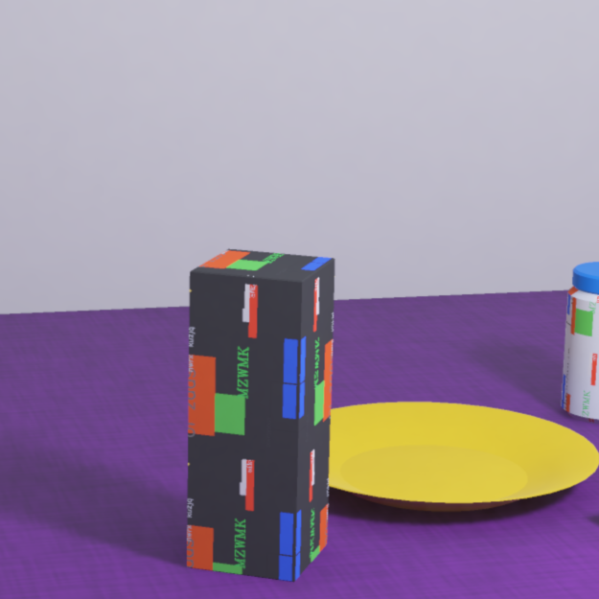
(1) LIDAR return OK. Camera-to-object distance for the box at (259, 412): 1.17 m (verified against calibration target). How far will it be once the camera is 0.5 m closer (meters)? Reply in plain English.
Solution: That comes to 0.67 m.
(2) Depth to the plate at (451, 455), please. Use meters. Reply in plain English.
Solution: That's 1.42 m.
